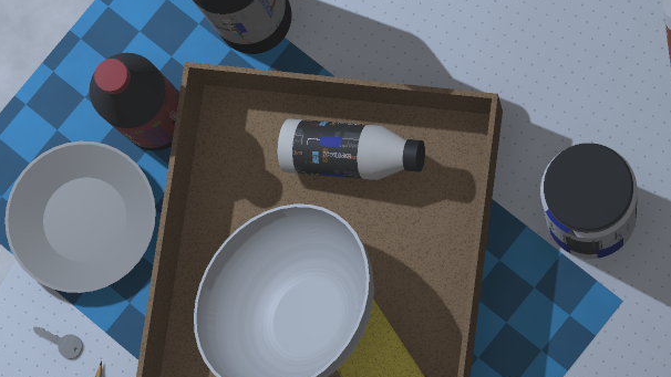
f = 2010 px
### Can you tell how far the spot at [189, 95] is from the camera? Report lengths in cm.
~193 centimeters

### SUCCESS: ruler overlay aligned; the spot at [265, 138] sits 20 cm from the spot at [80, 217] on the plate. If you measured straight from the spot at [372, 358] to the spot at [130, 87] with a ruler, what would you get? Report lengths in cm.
~34 centimeters

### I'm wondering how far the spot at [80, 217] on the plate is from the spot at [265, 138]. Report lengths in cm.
20 centimeters

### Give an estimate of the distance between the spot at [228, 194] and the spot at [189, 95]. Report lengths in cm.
~11 centimeters

